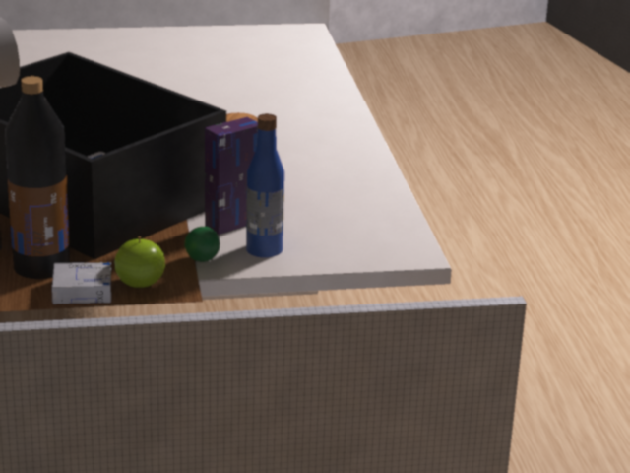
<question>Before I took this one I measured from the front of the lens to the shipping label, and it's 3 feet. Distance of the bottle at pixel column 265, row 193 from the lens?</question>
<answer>It's 7.8 feet away.</answer>
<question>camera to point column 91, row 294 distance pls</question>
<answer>Around 7.4 feet.</answer>
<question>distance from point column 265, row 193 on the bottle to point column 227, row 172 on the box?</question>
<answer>Just about 0.4 feet.</answer>
